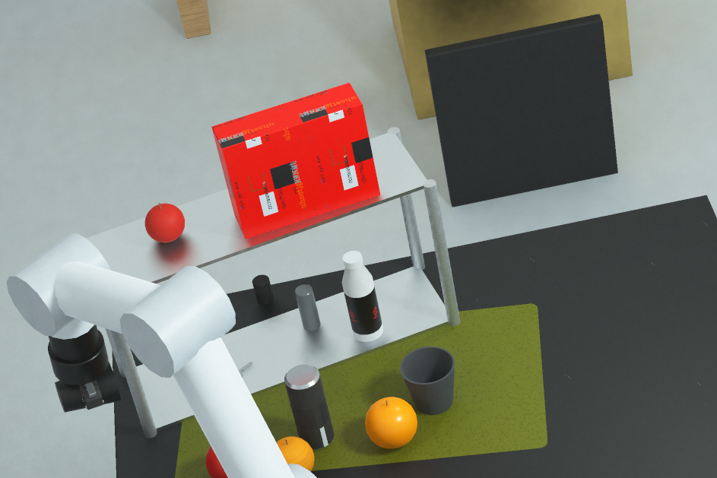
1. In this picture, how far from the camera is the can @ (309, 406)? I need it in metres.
2.89 meters
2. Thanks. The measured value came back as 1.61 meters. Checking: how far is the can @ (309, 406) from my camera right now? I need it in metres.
1.61 meters
